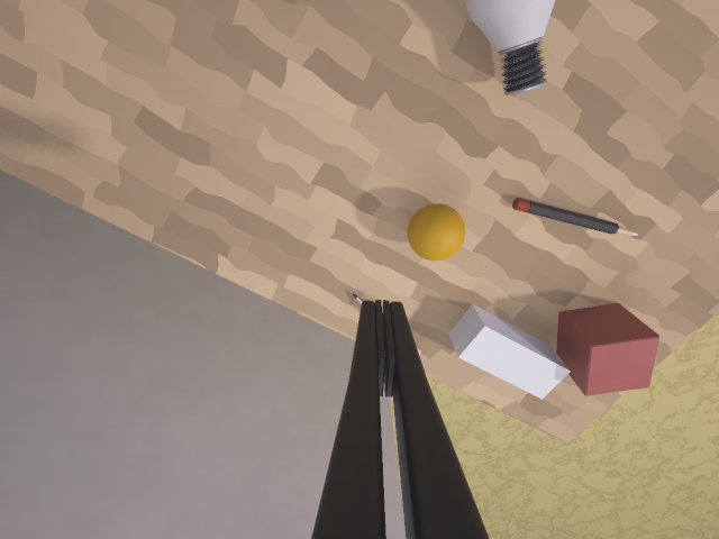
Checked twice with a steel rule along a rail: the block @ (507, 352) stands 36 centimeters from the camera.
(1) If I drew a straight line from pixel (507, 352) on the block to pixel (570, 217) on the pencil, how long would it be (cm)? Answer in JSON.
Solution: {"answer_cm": 13.6}
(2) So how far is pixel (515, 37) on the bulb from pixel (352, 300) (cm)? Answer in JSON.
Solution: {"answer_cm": 25.1}
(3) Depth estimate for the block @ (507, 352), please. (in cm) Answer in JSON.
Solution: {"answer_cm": 36}
